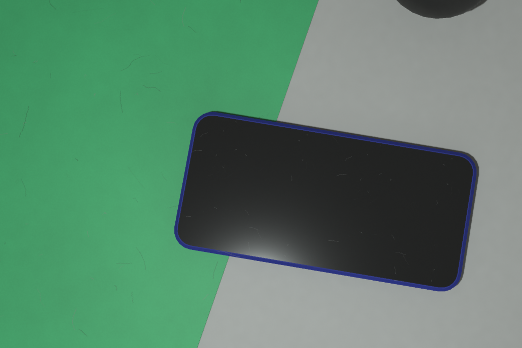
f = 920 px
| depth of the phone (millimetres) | 449 |
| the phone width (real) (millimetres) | 68 |
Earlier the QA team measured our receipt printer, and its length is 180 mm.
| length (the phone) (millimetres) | 141 |
